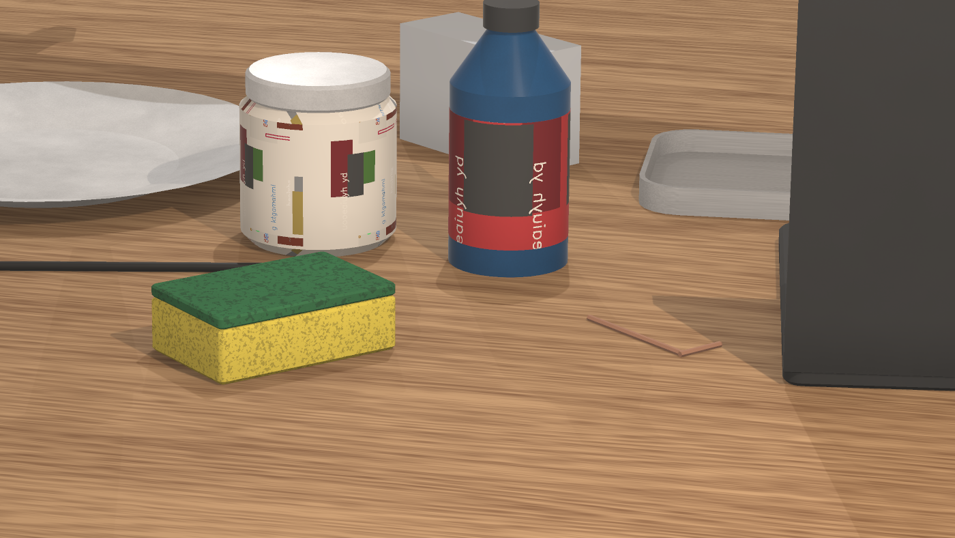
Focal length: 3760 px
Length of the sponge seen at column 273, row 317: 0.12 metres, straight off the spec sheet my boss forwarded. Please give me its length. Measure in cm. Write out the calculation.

Real span = 12.0 cm (from the question)
So the length is 12.0 cm.
